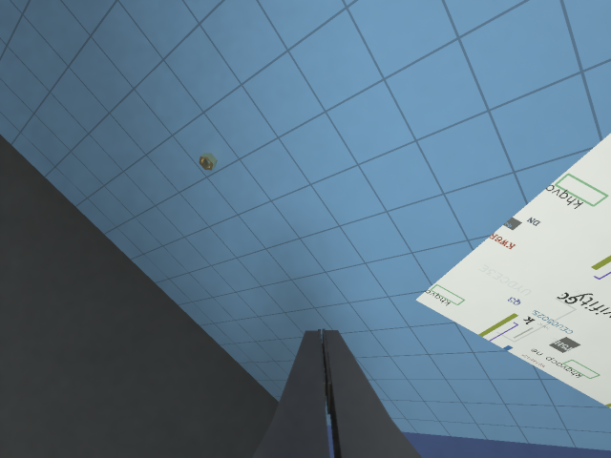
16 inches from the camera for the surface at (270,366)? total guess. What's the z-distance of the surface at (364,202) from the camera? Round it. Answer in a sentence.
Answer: The surface at (364,202) sits 12 inches from the camera.
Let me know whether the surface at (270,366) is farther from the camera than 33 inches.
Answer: no
